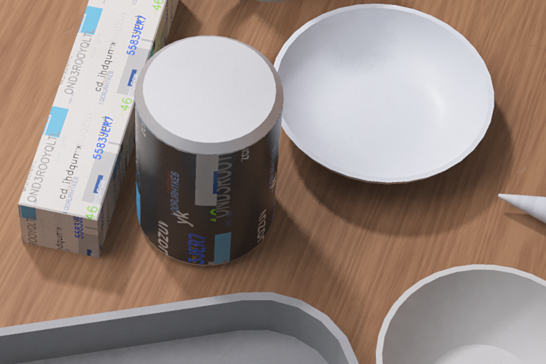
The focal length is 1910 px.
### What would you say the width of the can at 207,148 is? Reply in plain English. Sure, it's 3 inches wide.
You said it's 3 inches.

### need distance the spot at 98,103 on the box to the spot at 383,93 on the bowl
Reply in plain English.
I get 7 inches.

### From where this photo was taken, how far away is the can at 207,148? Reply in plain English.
The camera is 39 inches from the can at 207,148.

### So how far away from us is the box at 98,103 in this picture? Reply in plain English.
The camera is 43 inches from the box at 98,103.

